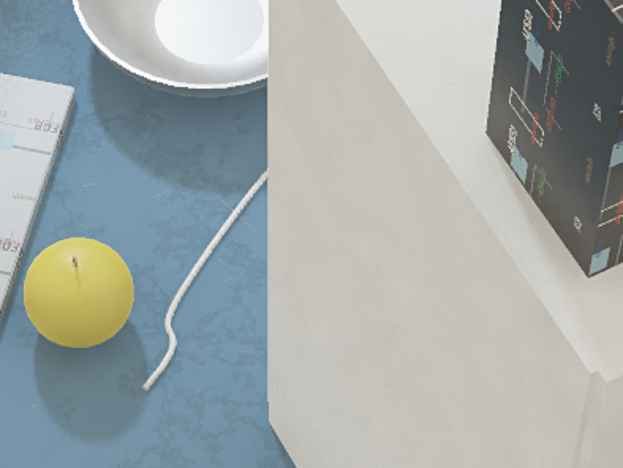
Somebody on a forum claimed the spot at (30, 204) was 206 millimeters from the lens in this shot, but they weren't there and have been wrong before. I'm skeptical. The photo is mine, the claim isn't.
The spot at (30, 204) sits 1744 millimeters from the camera.
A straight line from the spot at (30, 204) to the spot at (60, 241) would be 73 millimeters long.
